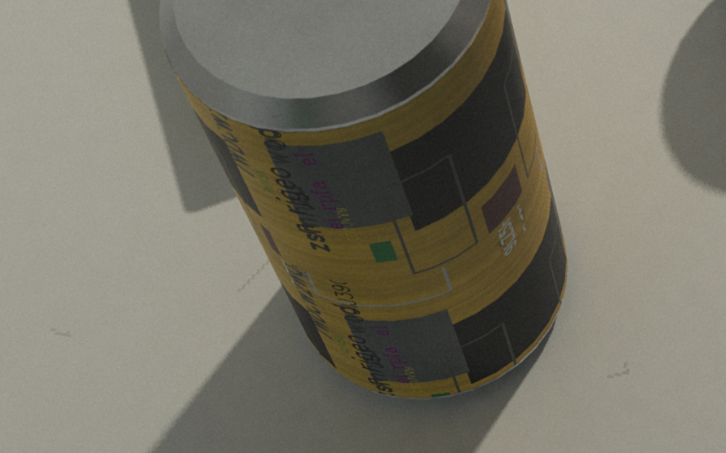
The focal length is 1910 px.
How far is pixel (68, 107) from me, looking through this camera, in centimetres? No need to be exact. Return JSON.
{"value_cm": 52}
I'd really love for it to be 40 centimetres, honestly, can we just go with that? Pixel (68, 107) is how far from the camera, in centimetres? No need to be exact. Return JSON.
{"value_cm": 52}
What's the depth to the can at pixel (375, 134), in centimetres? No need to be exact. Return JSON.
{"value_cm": 35}
